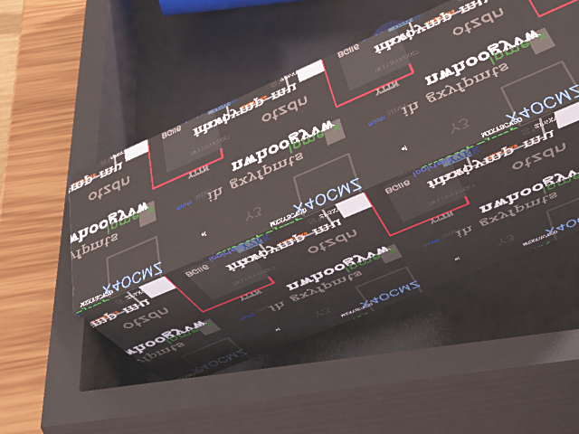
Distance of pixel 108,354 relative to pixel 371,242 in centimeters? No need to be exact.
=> 11 cm
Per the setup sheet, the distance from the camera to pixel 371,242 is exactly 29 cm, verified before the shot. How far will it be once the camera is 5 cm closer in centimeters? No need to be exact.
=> 24 cm
